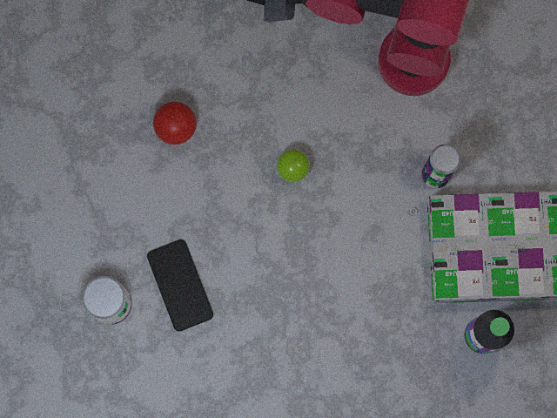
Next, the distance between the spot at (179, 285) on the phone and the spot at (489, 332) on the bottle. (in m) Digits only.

0.56

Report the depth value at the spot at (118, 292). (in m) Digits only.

2.17

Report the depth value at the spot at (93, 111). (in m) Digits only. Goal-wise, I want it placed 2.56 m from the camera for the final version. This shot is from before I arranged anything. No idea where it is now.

2.34

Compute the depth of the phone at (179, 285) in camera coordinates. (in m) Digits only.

2.27

